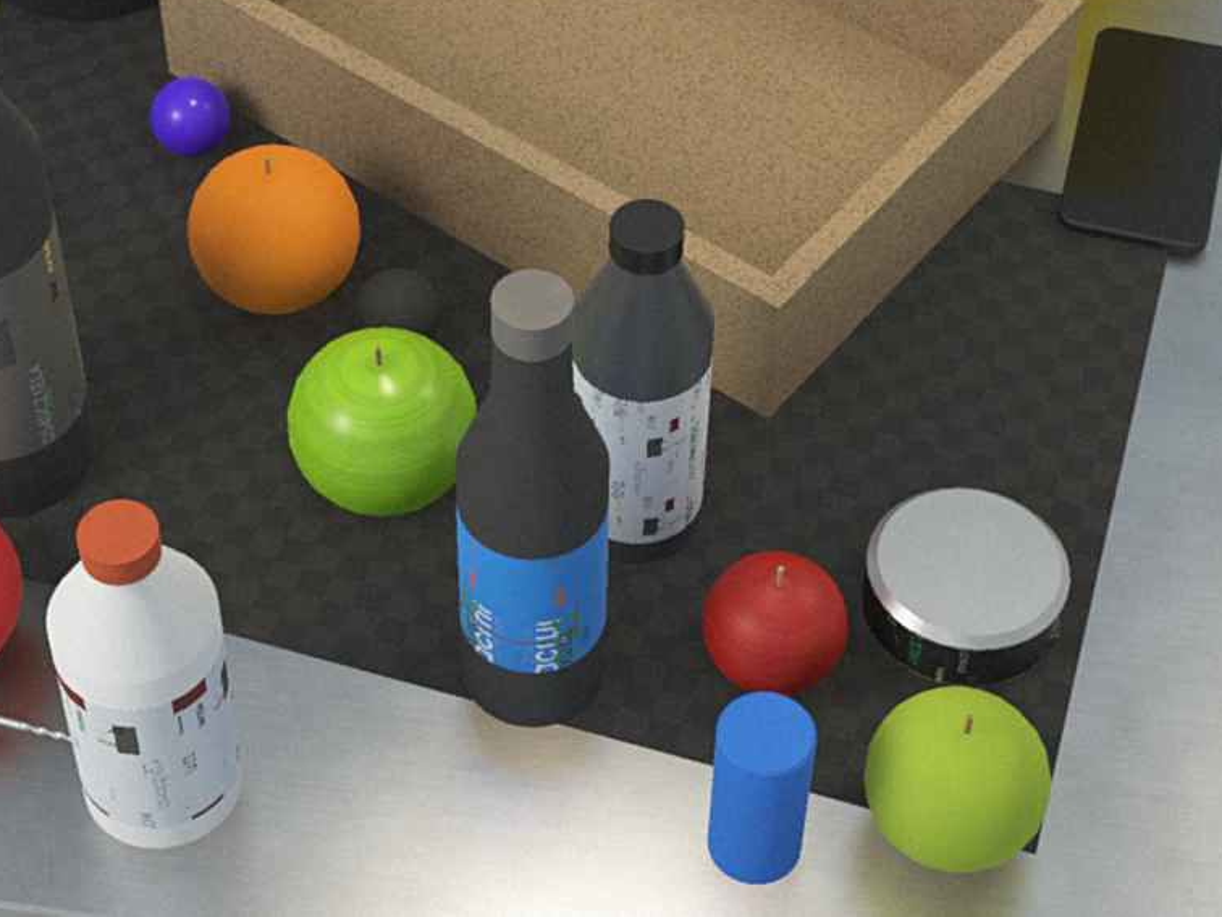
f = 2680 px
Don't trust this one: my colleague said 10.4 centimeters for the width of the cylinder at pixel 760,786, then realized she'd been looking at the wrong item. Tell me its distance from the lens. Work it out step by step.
Real size ≈ 3.7 cm
Edge pixels: (711, 783), (808, 792)
Size in the image = sqrt((808 - 711)^2 + (792 - 783)^2) = 97 px
Distance from the camera = focal length * real size / size in the image = 2680 * 3.7 / 97 = 102.2 cm
